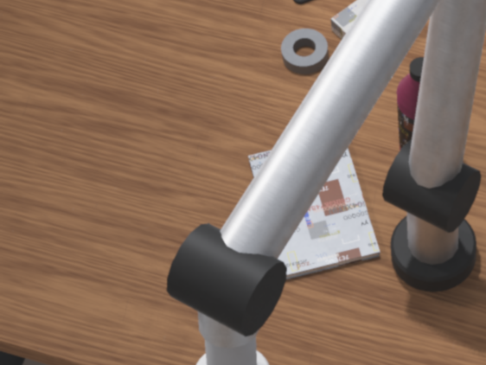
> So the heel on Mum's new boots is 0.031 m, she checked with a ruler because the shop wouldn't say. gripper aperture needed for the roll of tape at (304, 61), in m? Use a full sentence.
The span of the roll of tape at (304, 61) from edge to edge is 0.06 m.
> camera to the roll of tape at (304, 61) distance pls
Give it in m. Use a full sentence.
In camera coordinates, the roll of tape at (304, 61) has a depth of 2.77 m.
